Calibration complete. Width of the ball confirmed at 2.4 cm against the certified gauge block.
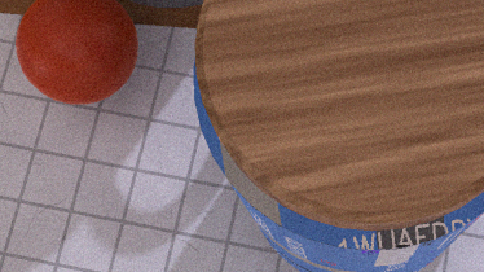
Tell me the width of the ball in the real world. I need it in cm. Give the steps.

Real span = 2.4 cm (given)
So the width is 2.4 cm.
